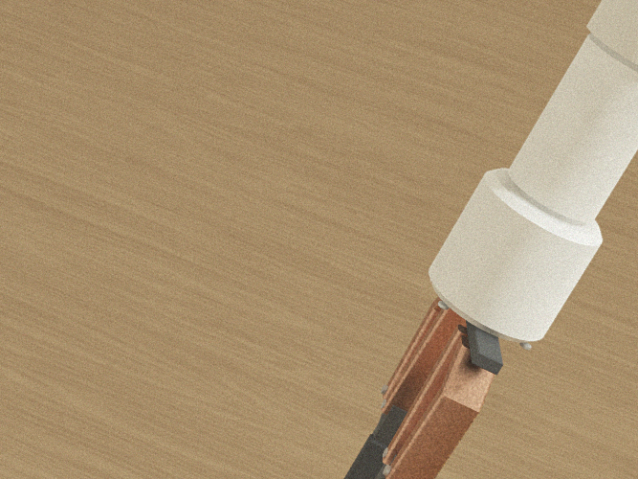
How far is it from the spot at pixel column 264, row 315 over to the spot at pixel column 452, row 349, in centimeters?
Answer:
233.6
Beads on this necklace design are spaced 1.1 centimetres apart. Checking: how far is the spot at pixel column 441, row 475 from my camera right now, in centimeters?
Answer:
278.4
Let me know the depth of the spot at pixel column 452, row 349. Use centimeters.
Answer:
74.7
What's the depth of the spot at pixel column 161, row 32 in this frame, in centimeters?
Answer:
390
